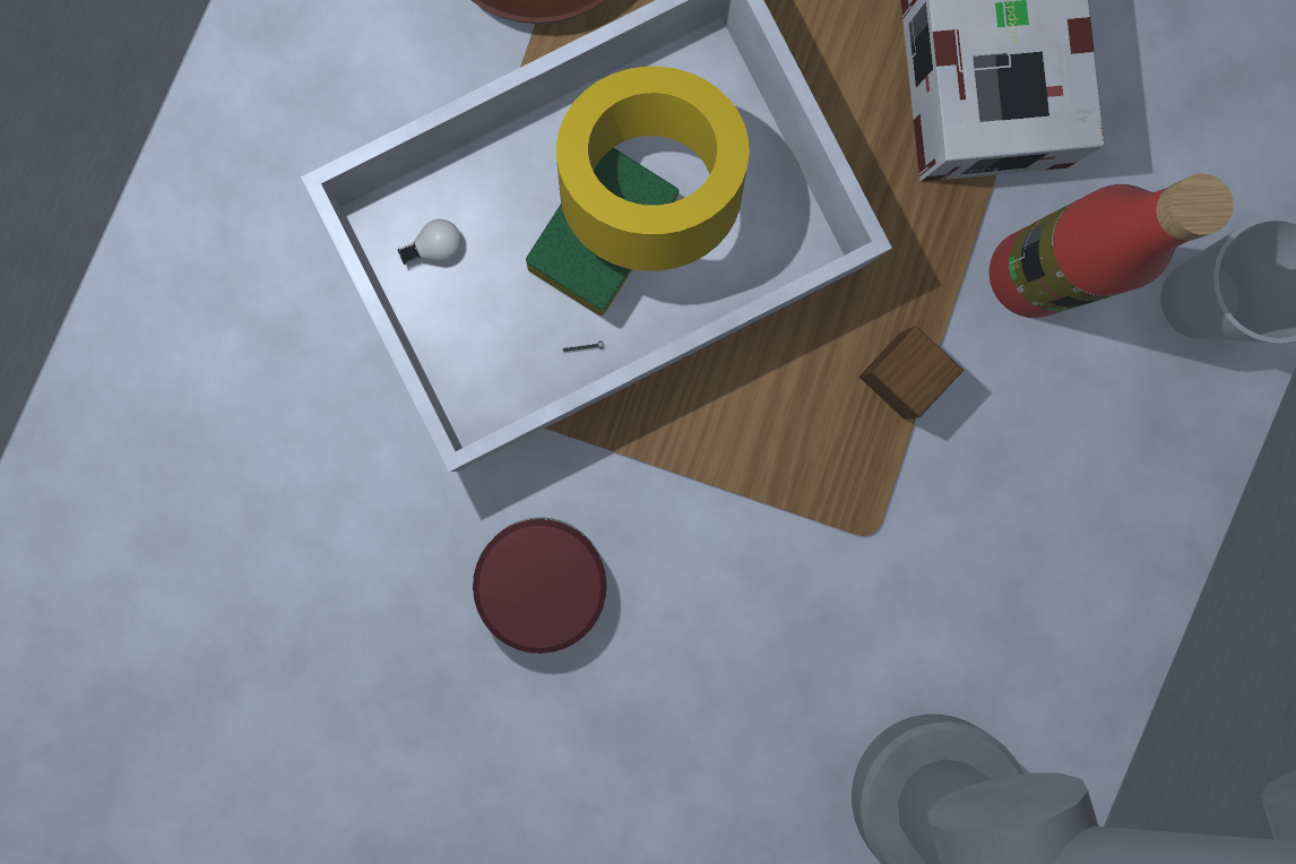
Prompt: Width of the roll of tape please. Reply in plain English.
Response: 11cm

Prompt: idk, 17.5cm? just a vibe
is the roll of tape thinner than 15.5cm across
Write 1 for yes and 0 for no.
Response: 1

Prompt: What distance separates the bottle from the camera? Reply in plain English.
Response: 70.5cm from the camera.

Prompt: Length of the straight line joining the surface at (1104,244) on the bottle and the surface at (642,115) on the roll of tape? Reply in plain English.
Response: About 27.9cm.

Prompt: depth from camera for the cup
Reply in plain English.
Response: Its depth is about 85.6cm.

